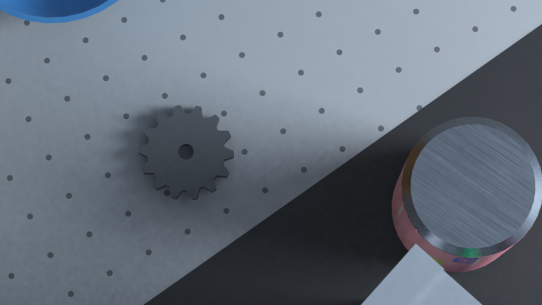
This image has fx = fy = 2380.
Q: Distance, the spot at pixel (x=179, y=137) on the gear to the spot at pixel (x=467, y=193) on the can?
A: As the crow flies, the spot at pixel (x=179, y=137) on the gear to the spot at pixel (x=467, y=193) on the can is 184 mm.
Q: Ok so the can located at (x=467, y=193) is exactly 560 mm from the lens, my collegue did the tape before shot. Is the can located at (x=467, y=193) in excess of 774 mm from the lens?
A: no
